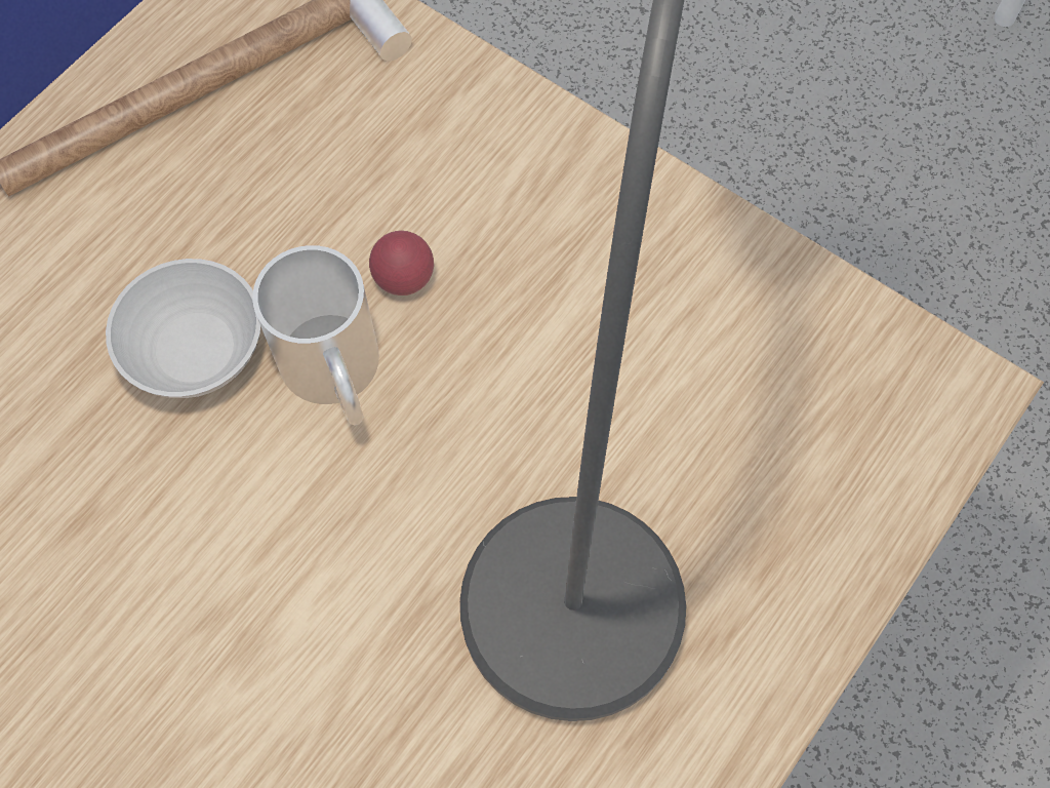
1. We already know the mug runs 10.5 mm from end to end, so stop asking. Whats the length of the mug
Roughly 10.5 cm. The 10.5 mm figure must have the wrong number or unit.
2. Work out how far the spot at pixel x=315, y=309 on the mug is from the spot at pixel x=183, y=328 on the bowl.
approximately 8.9 cm
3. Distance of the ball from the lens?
approximately 83.4 cm
